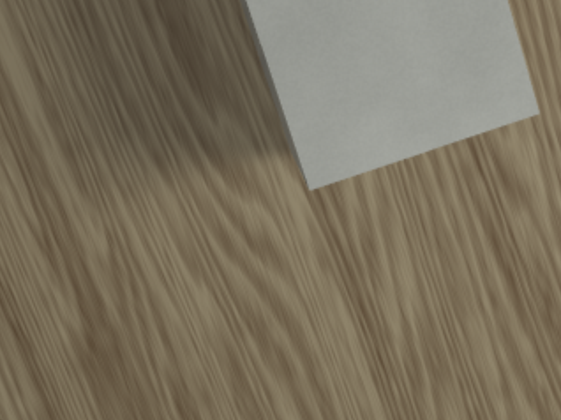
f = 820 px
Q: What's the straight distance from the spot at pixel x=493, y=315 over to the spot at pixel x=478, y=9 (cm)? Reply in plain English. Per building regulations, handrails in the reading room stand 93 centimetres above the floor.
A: About 12.4 cm.
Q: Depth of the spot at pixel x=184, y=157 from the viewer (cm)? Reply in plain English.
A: The depth is 27.6 cm.
